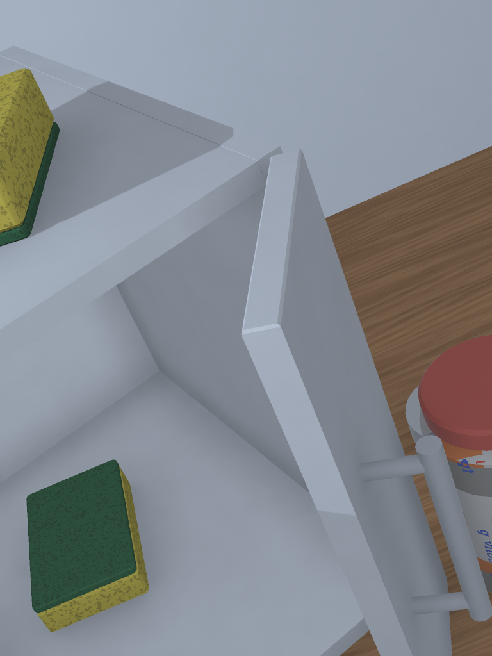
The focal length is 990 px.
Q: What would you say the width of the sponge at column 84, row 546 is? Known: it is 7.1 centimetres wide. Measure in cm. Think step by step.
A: True size = 7.1 cm (from the question)
There's nothing to calculate: the width is 7.1 cm.
